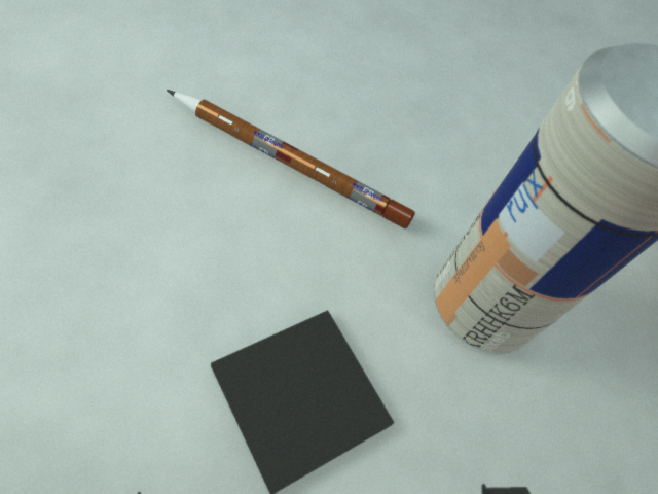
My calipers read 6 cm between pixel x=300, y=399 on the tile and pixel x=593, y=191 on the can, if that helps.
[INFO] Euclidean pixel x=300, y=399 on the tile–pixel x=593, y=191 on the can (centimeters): 6
